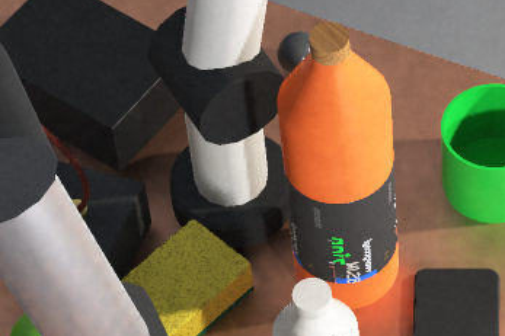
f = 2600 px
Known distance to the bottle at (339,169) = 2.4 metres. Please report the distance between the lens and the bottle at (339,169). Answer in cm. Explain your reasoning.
Depth = 240.0 cm (given)
No estimate is needed, so the answer is 240.0 cm.
